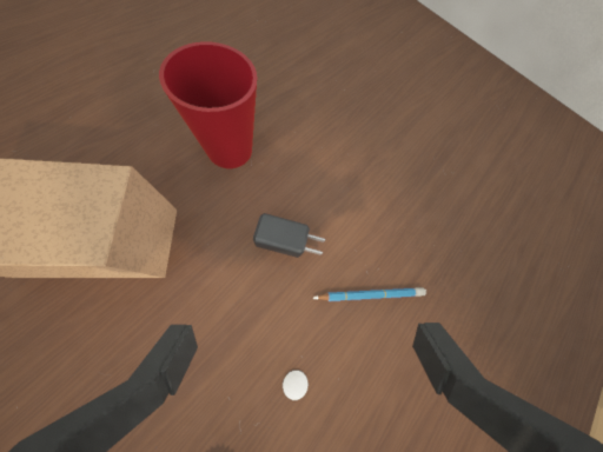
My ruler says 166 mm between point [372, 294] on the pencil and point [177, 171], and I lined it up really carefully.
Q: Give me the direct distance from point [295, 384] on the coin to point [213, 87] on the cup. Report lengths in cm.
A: 19.2cm.
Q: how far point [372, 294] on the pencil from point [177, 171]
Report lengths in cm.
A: 16.6cm.
